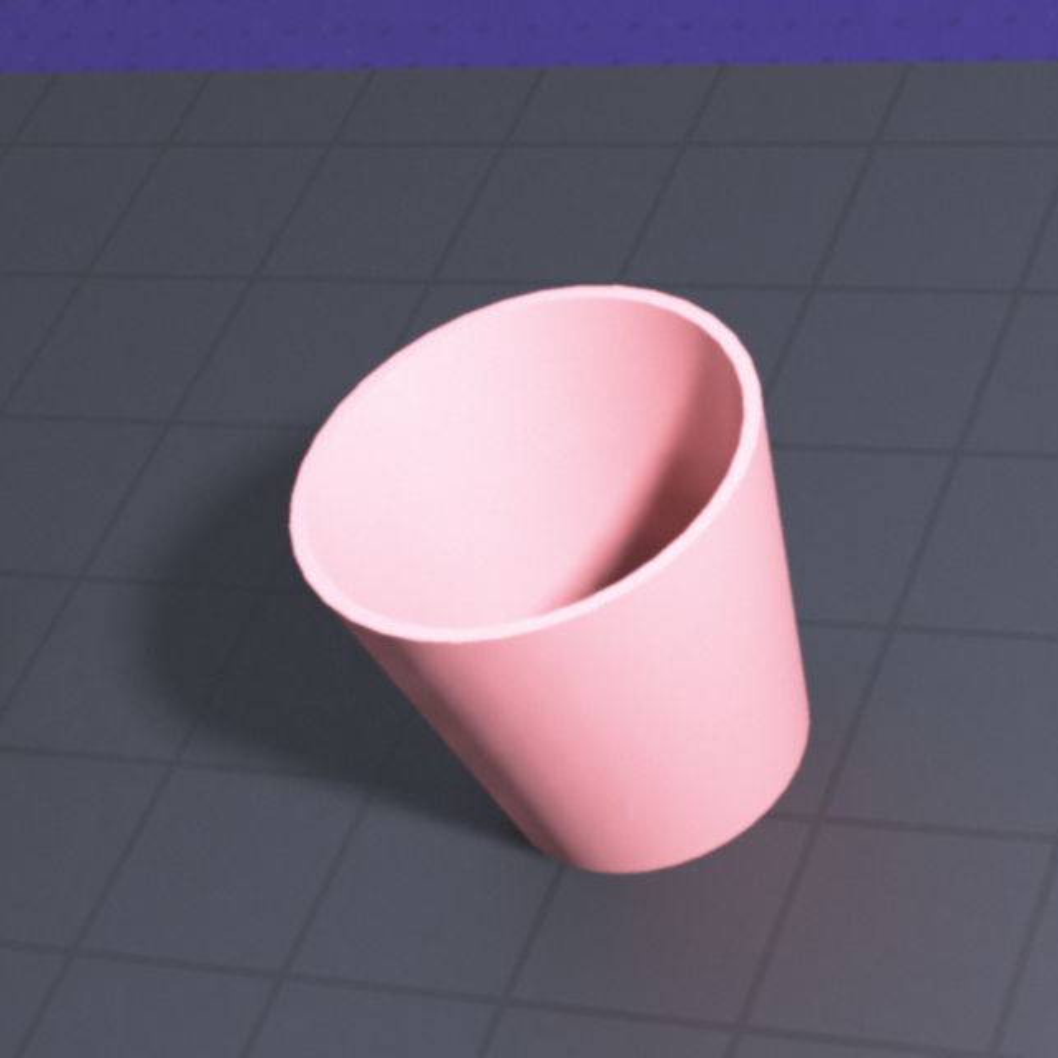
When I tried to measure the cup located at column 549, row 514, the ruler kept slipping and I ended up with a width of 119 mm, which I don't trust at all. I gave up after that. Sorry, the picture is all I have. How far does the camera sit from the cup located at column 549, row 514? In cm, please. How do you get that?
Physical span ≈ 10.9 cm
Endpoints: (420, 340), (791, 774)
Span in pixels = sqrt((791 - 420)^2 + (774 - 340)^2) = 571 px
Focal length ≈ 3390 px
Depth = focal length * physical span / span in pixels = 3390 * 10.9 / 571 = 64.7 cm
